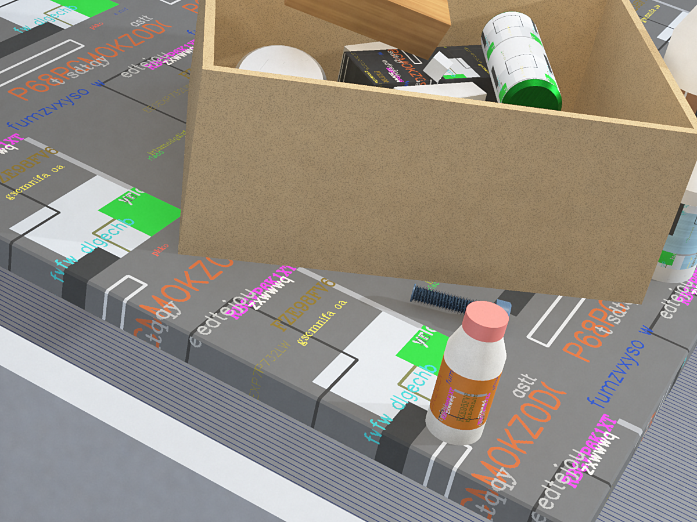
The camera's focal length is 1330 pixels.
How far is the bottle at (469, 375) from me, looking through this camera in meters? 0.919
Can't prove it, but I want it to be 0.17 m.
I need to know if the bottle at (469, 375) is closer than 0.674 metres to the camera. No
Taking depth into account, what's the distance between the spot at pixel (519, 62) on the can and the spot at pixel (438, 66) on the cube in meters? 0.078
